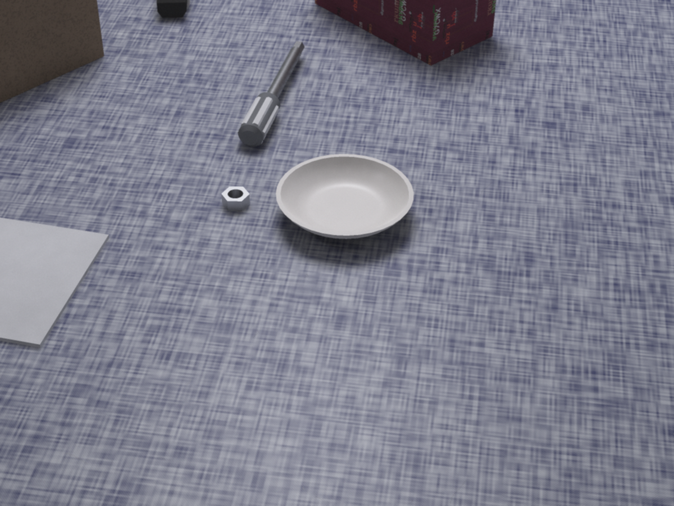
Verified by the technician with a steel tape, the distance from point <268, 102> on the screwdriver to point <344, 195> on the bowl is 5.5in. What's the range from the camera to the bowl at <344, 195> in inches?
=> 40.6in
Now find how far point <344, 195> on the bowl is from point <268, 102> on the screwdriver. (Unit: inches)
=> 5.5in
